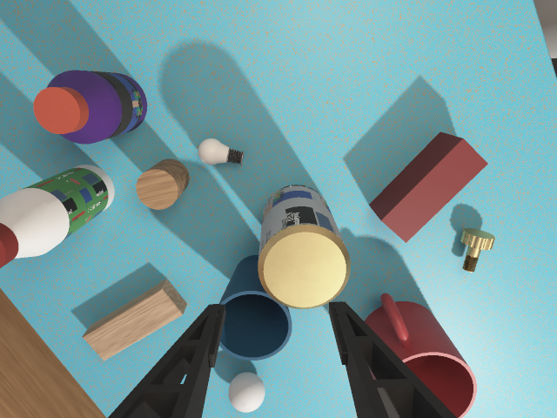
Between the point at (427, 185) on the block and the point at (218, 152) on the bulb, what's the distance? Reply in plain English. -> Measured point to point, the point at (427, 185) on the block and the point at (218, 152) on the bulb are 18.3 cm apart.
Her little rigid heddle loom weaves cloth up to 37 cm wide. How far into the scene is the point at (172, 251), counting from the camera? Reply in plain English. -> The depth at the point at (172, 251) is 40.8 cm.
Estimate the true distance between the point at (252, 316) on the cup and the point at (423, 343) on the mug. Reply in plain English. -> As the crow flies, the point at (252, 316) on the cup to the point at (423, 343) on the mug is 15.7 cm.
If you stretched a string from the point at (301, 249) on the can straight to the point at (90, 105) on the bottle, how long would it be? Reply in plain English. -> A string stretched from the point at (301, 249) on the can to the point at (90, 105) on the bottle would measure 17.5 cm.
